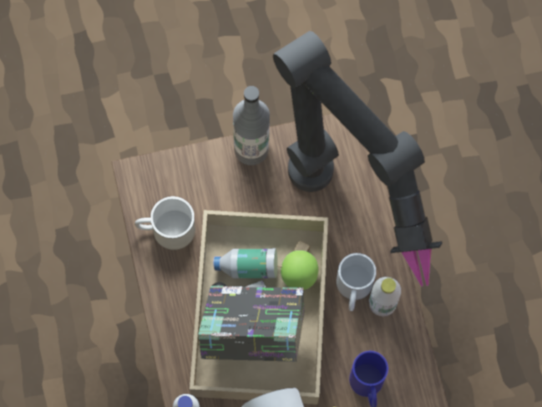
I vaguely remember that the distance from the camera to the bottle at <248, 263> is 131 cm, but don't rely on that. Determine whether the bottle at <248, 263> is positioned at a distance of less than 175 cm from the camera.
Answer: no
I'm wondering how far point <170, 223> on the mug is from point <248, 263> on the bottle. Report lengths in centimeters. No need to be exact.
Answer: 21
